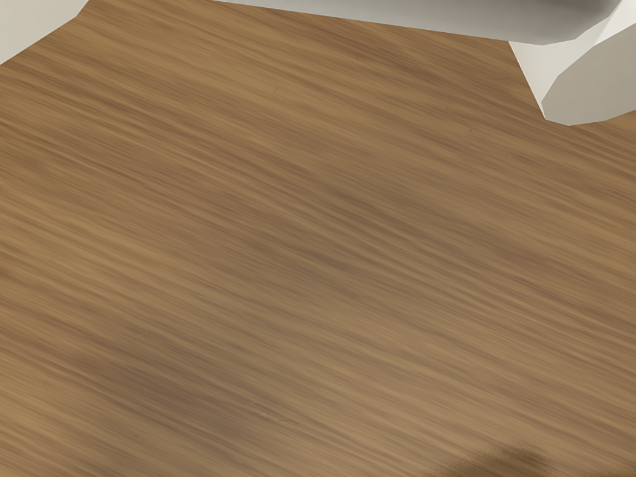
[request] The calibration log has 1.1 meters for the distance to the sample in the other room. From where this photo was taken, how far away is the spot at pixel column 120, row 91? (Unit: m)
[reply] 0.768
